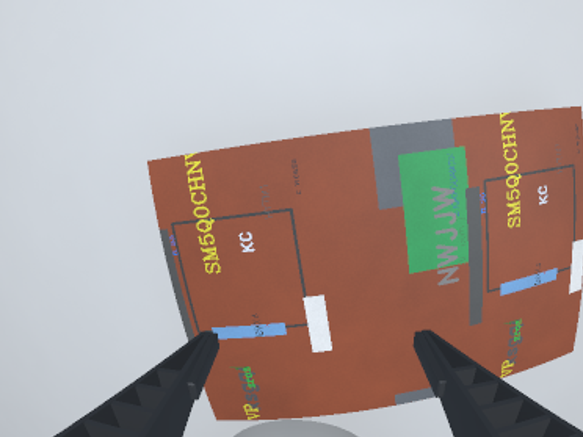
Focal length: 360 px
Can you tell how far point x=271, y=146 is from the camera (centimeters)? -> approximately 12 centimetres
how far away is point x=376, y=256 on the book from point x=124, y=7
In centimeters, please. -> approximately 15.2 centimetres
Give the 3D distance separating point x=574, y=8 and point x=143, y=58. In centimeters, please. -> approximately 20.7 centimetres
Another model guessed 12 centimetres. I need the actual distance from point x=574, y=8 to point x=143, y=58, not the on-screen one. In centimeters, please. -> approximately 20.7 centimetres
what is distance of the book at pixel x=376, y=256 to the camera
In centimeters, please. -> approximately 12.6 centimetres
